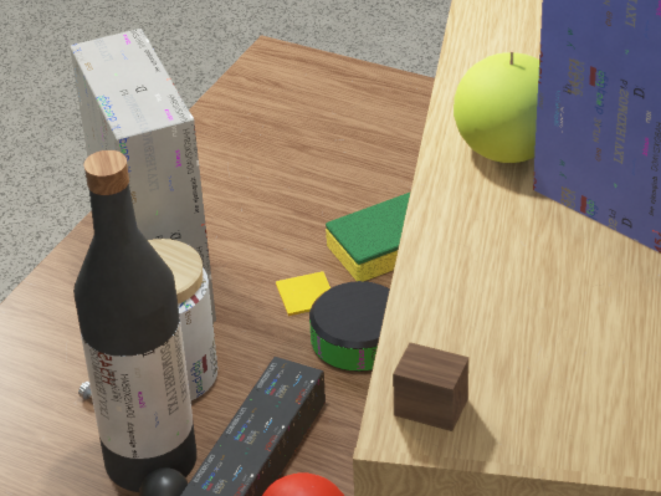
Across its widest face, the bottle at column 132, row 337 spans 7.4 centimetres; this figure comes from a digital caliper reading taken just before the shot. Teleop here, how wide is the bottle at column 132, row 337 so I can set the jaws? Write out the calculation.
Physical size ≈ 7.4 cm, as given
No estimate is needed, so the answer is 7.4 cm.
